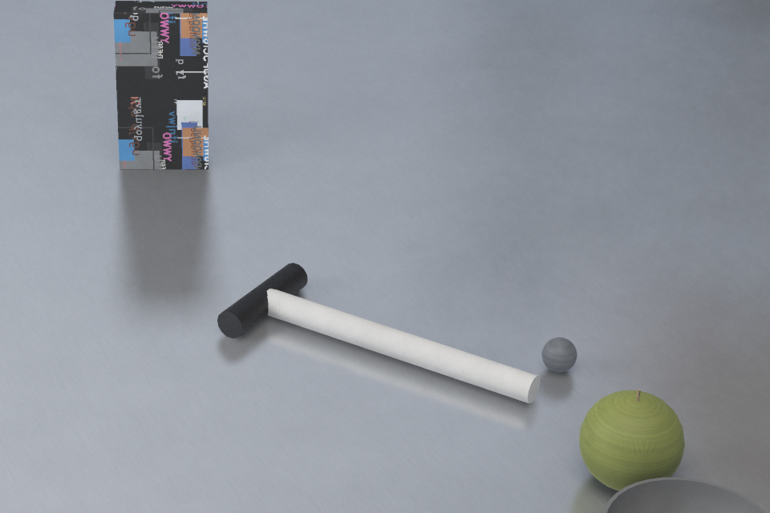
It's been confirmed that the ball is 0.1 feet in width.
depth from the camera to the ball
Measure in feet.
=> approx. 4.5 feet
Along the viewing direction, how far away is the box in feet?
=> approx. 5.6 feet
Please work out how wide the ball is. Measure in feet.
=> 0.1 feet
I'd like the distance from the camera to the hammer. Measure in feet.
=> approx. 4.6 feet
